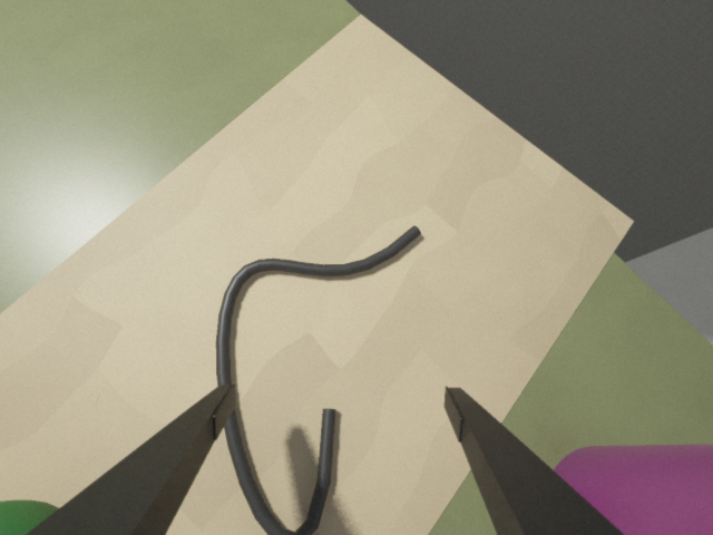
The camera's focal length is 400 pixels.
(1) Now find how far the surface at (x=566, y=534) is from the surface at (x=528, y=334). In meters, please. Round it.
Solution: Just about 0.13 meters.
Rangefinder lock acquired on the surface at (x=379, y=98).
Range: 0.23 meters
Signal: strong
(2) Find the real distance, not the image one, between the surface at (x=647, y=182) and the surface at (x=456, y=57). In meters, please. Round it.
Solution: 0.35 meters
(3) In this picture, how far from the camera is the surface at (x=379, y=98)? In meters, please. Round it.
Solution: Using the given value, 0.23 meters.
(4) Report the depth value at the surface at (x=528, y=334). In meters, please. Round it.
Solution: 0.2 meters.
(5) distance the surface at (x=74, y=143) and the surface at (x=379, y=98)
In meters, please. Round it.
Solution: Straight line: 0.16 meters.
